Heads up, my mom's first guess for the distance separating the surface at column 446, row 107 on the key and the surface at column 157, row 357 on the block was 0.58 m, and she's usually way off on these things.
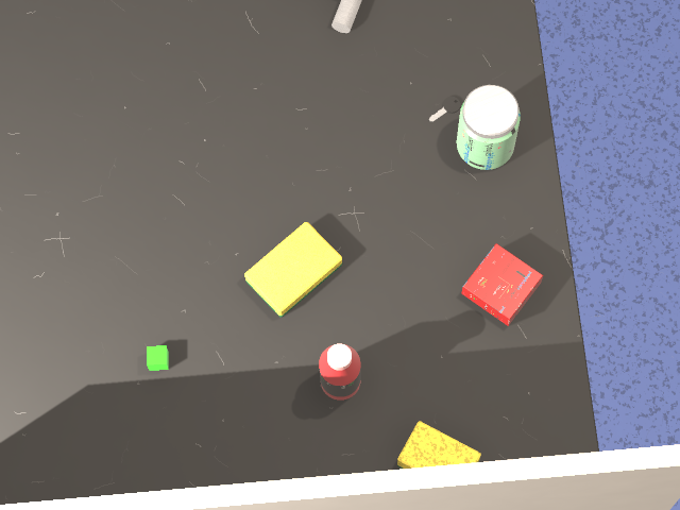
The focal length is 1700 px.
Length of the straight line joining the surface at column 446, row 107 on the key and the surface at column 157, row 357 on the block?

0.52 m

